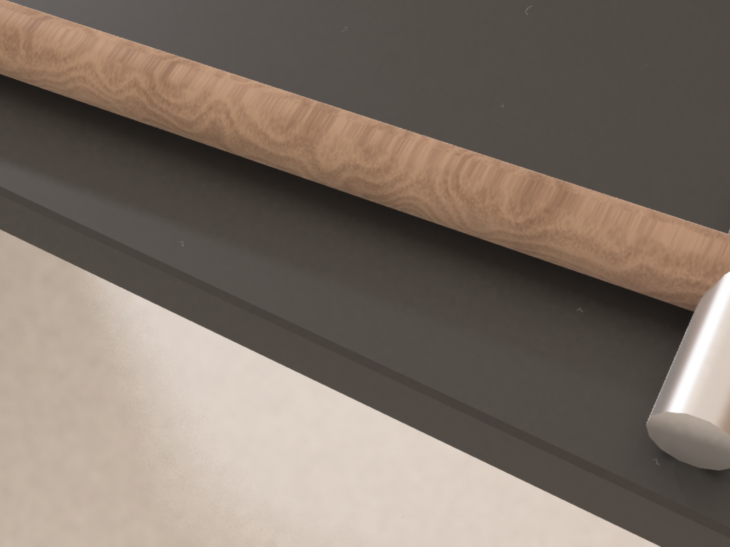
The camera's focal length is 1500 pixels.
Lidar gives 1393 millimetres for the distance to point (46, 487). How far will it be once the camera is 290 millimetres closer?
1103 millimetres
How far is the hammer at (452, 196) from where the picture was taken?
454 millimetres
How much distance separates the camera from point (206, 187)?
491 millimetres
